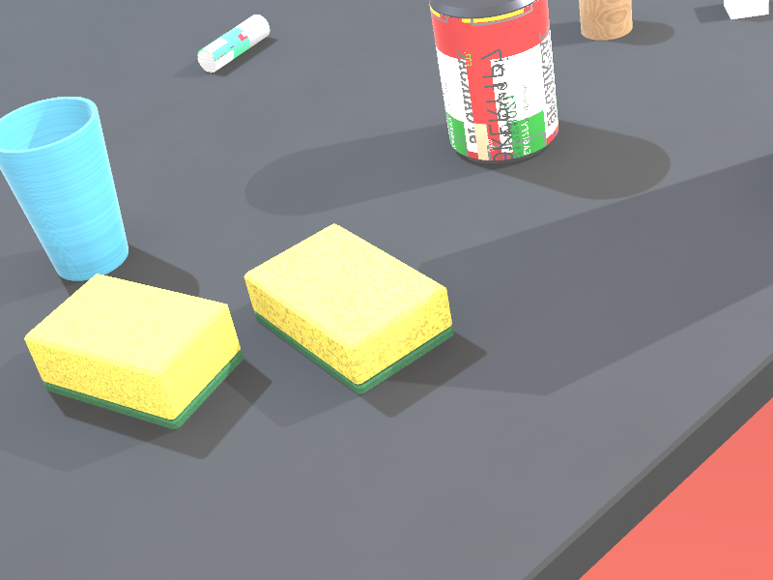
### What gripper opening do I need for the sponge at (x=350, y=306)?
0.072m.

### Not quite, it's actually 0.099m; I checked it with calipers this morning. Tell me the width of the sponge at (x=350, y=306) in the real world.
0.099m.

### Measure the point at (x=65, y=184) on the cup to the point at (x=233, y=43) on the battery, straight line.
0.431m.

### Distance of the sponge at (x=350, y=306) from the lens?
0.853m.

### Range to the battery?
1.335m.

